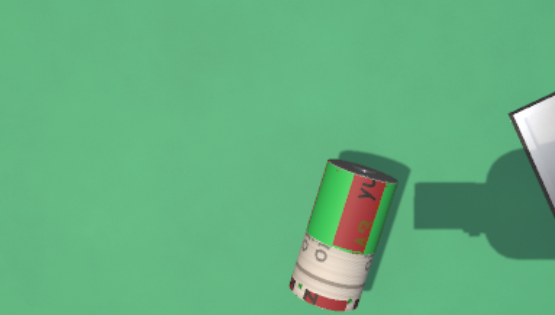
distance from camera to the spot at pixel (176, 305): 12.2 inches
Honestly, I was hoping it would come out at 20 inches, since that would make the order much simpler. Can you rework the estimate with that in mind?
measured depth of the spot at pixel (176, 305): 12.2 inches
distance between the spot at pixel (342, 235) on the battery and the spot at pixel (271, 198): 1.9 inches
